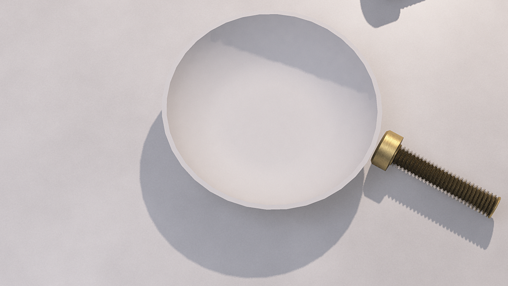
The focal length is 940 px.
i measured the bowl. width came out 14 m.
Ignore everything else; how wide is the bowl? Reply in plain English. 14 m can't be right. It looks like about 13.9 cm.
